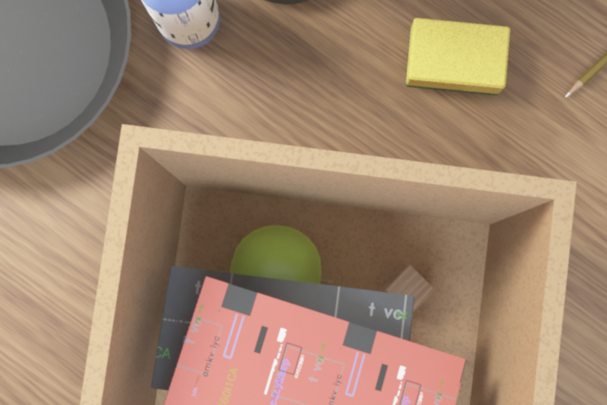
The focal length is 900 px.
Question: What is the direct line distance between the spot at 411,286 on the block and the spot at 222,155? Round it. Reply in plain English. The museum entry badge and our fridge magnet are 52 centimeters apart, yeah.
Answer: The distance from the spot at 411,286 on the block to the spot at 222,155 is 25 centimeters.

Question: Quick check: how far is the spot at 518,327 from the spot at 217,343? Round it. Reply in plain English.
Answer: Between the spot at 518,327 and the spot at 217,343, the distance is 21 centimeters.

